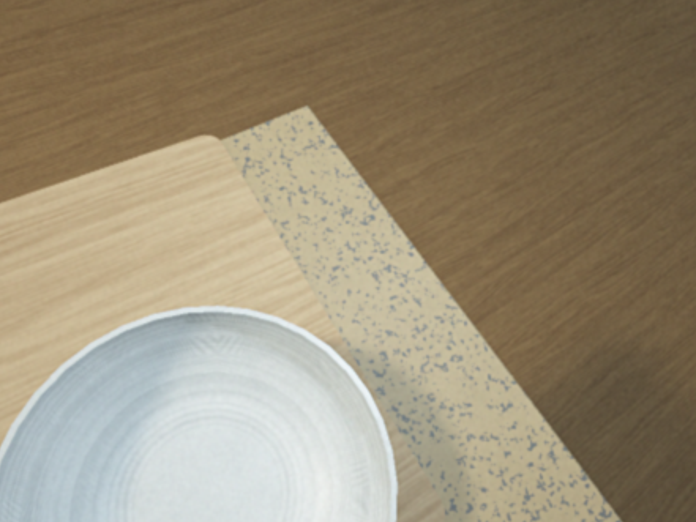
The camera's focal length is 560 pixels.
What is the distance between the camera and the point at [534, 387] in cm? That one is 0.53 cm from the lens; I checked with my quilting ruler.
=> Roughly 129.7 cm. The 0.53 cm figure must have the wrong number or unit.
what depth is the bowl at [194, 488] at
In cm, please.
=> 32.7 cm
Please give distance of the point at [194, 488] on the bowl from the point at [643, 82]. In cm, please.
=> 198.8 cm
